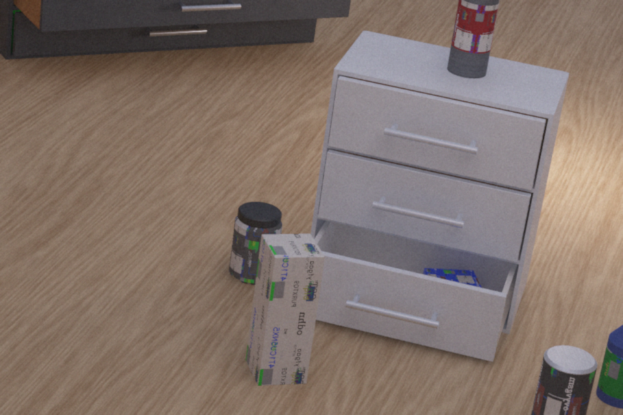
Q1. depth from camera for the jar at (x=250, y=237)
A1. The jar at (x=250, y=237) sits about 8.6 ft away.

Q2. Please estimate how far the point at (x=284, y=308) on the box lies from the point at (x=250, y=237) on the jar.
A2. Roughly 1 ft.

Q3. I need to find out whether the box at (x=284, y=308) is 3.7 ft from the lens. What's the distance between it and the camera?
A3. 7.6 ft, roughly.

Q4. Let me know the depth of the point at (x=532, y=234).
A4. It's about 8.6 ft away.

